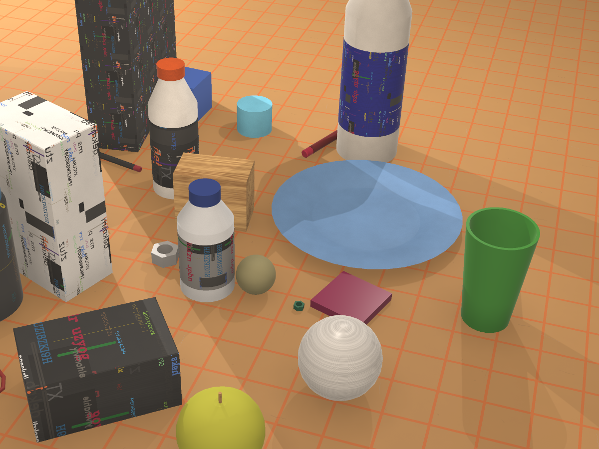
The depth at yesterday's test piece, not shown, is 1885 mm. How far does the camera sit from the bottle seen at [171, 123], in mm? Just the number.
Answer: 996
